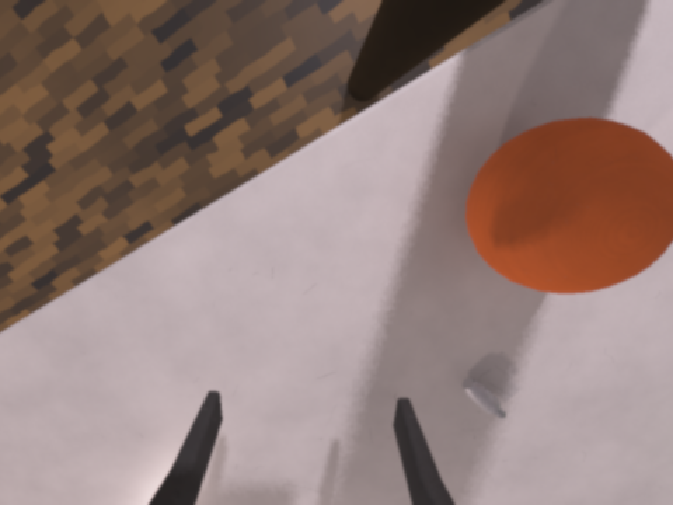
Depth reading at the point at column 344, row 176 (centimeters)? 16.2 cm.
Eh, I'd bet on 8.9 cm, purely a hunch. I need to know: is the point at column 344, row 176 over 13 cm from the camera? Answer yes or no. Yes.
